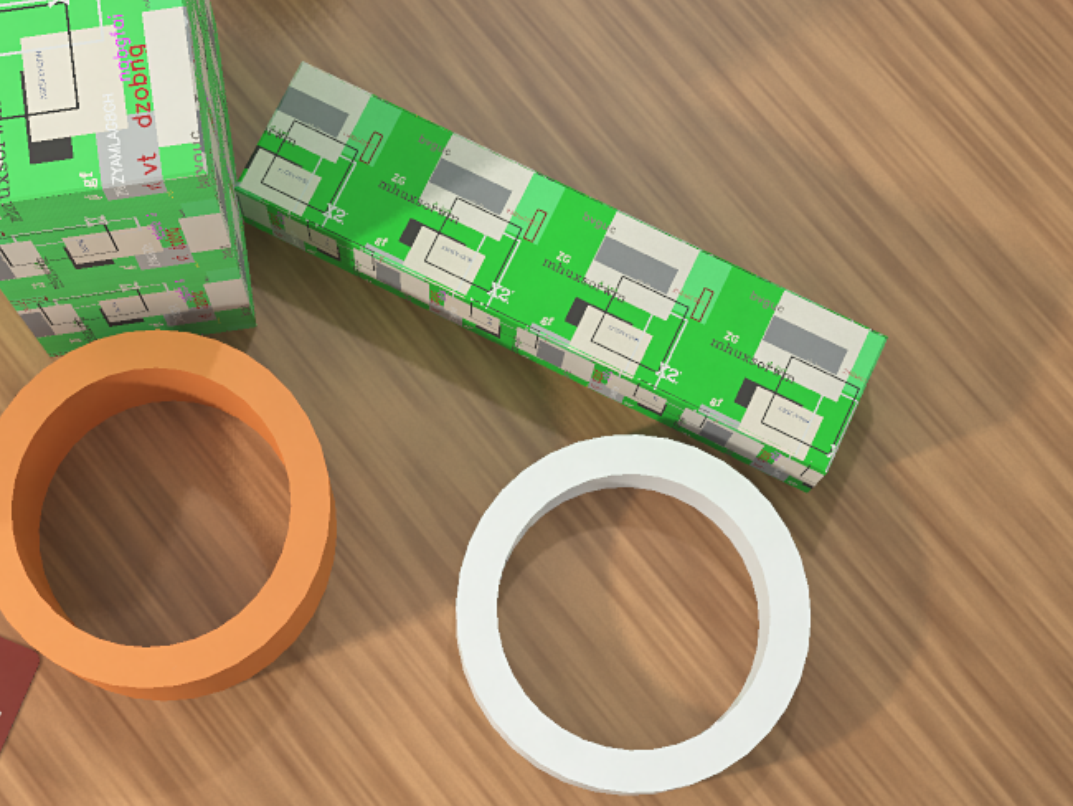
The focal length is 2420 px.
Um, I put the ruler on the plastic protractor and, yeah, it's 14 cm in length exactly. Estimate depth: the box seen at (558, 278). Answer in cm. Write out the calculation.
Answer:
Actual size ≈ 18.4 cm
Edges: (265, 134), (851, 416)
Apparent size = √((851 - 265)² + (416 - 134)²) = 650 px
Depth = focal length × actual size / apparent size = 2420 × 18.4 / 650 = 68.5 cm
